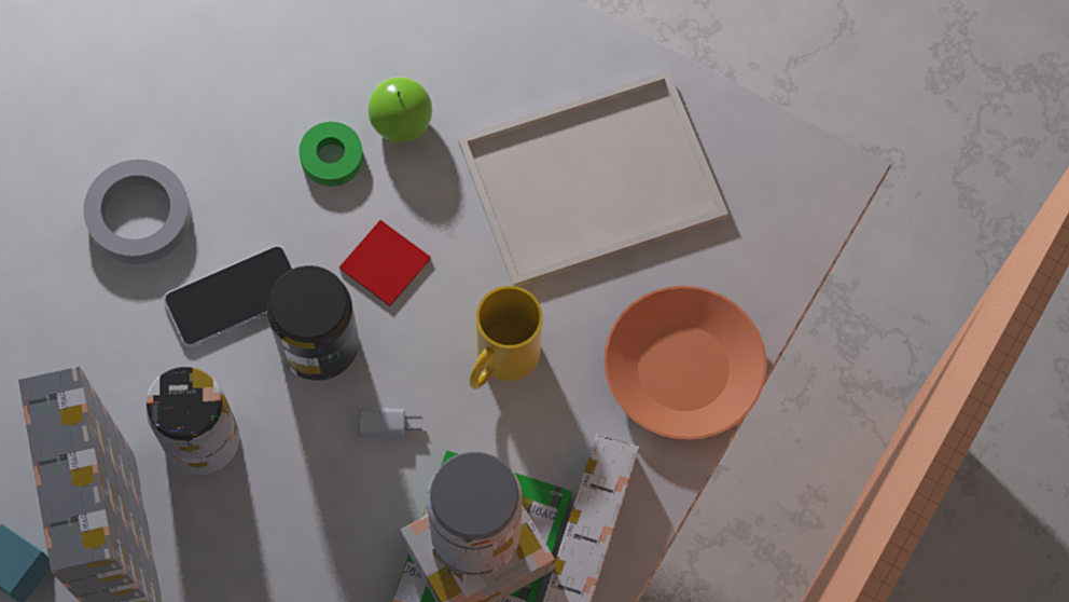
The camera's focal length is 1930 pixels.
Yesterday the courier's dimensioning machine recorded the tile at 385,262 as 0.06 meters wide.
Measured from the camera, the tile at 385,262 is 1.75 meters away.
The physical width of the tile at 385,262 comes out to 0.06 meters.
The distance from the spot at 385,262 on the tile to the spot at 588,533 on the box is 0.32 meters.
